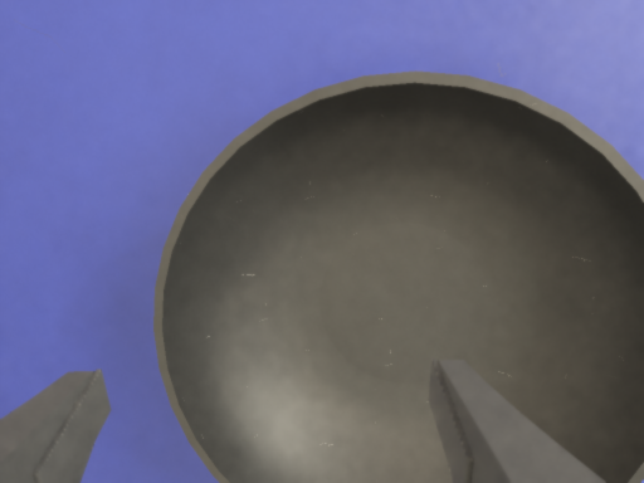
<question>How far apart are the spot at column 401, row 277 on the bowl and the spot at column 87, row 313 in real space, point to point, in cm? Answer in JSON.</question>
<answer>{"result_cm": 13.4}</answer>
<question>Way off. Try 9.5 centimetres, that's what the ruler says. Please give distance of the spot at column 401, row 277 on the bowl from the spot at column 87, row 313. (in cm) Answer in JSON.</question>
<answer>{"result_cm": 9.5}</answer>
